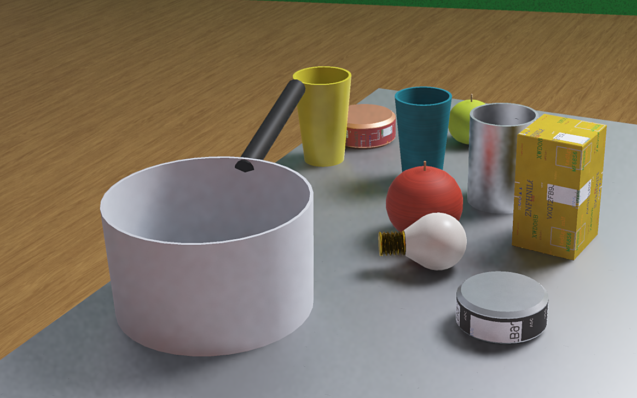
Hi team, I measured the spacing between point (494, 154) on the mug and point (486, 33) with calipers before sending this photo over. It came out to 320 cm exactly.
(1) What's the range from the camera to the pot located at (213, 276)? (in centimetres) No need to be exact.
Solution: 101 cm
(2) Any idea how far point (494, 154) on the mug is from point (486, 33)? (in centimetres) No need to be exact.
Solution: 320 cm
